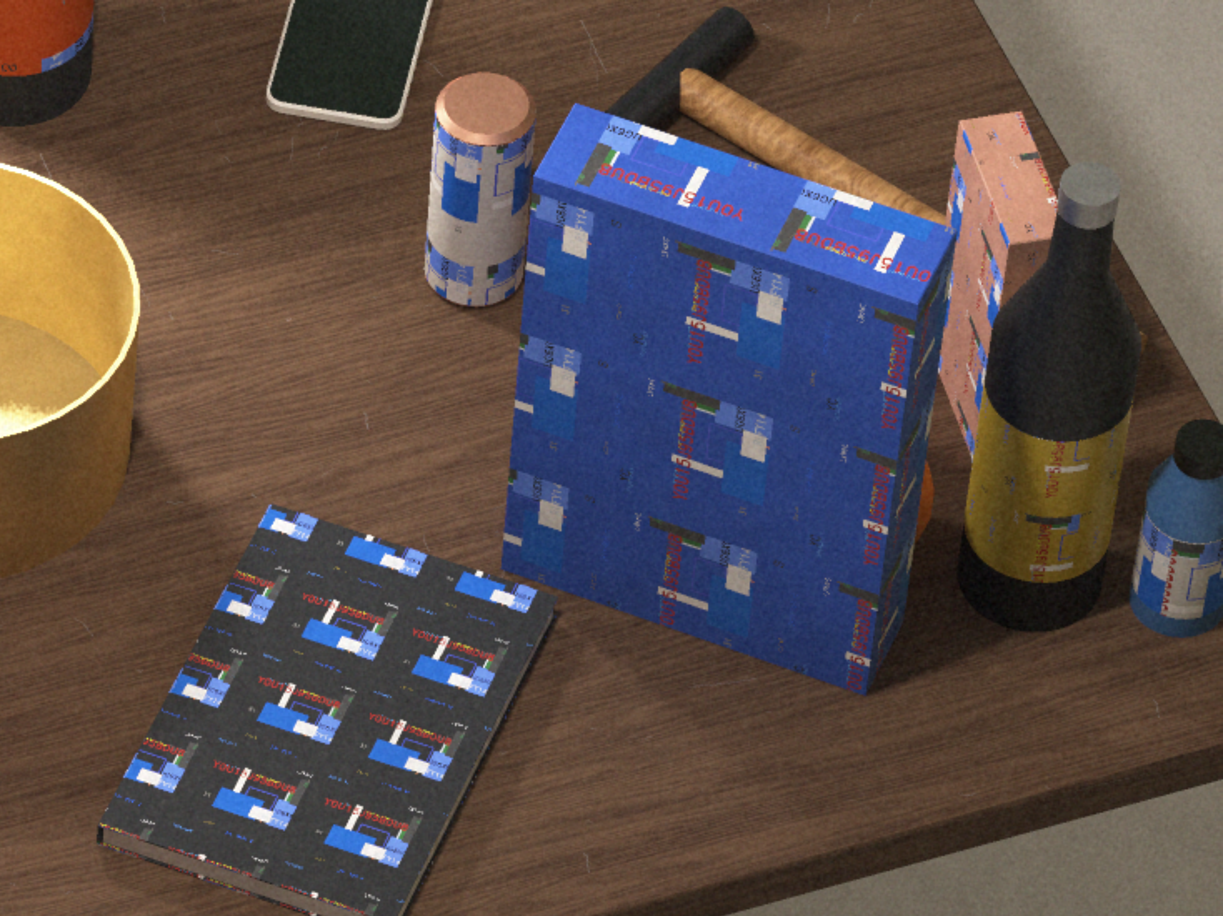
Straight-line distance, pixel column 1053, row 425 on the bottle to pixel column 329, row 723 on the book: 40 cm.
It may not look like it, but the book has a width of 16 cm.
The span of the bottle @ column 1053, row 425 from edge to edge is 7 cm.
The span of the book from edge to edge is 16 cm.
